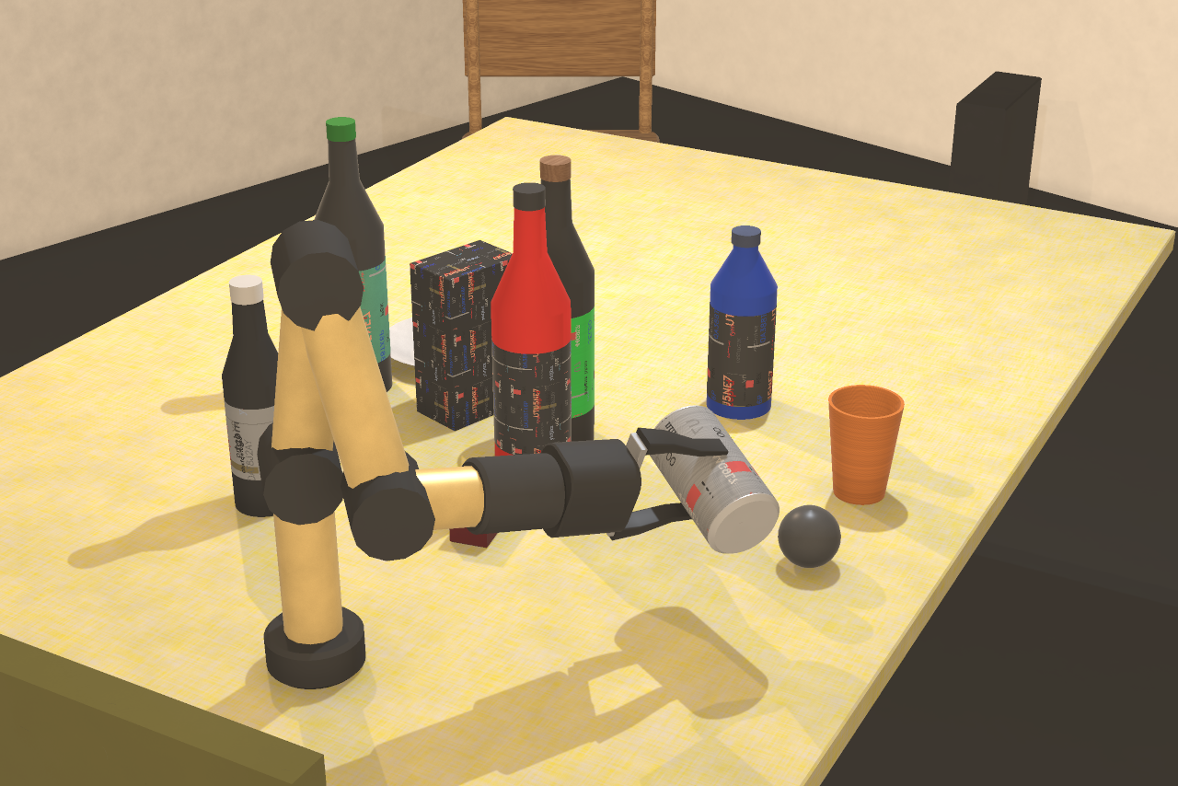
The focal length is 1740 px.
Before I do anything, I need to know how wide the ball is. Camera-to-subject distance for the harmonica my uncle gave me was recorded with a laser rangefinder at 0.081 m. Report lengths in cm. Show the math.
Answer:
Distance from the camera ≈ 155.4 cm
Opposite edges: (778, 536), (840, 536)
Span in the image = 840 - 778 = 62 px
Physical span = distance from the camera * span in the image / focal length = 155.4 * 62 / 1740 = 5.5 cm
